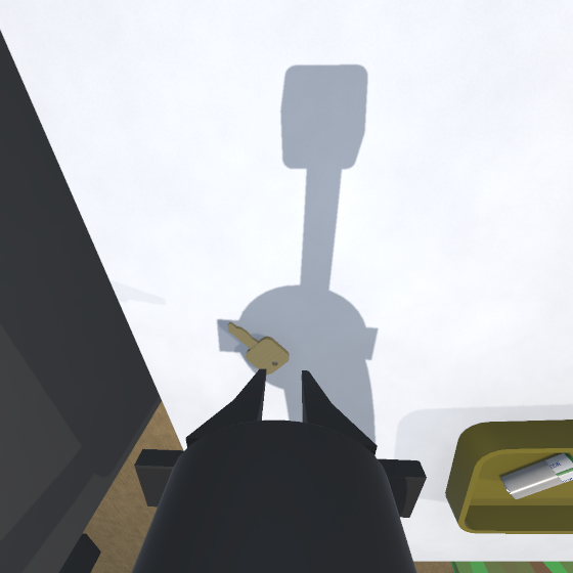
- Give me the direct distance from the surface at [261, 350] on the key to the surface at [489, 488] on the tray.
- 22.8 centimetres
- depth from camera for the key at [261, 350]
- 17 centimetres
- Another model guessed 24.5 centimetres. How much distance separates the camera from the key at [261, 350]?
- 17 centimetres
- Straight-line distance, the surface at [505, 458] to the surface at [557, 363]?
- 9 centimetres
